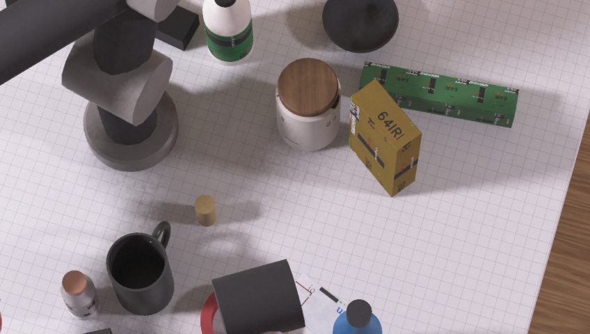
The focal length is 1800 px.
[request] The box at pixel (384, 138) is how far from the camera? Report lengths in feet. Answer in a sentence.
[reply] The camera sees the box at pixel (384, 138) at a depth of 7.3ft.
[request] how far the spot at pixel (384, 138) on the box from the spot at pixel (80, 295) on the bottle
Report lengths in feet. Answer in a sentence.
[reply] In the real scene, the spot at pixel (384, 138) on the box and the spot at pixel (80, 295) on the bottle are separated by 1.4ft, point to point.
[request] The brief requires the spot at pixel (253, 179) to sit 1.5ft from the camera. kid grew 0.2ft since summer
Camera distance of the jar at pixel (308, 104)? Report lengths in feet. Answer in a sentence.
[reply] The z-distance from the camera to the jar at pixel (308, 104) is 7.5ft.
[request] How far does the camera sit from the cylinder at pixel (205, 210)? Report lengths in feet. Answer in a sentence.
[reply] The depth at the cylinder at pixel (205, 210) is 7.6ft.
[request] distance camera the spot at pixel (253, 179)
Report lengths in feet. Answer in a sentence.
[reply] The depth of the spot at pixel (253, 179) is 7.8ft.
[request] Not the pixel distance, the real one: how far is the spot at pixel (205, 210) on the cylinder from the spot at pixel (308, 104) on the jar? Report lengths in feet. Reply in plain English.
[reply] Straight-line distance, the spot at pixel (205, 210) on the cylinder to the spot at pixel (308, 104) on the jar: 0.6ft.
